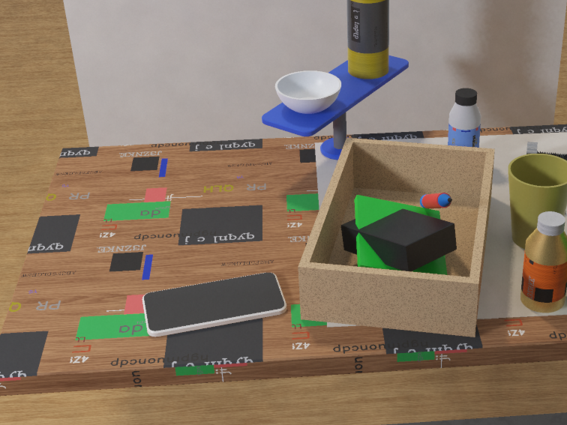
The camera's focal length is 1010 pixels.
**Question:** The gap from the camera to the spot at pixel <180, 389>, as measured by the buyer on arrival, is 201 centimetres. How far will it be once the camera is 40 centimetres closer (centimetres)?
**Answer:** 161 centimetres.

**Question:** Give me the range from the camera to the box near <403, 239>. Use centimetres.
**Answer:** 115 centimetres.

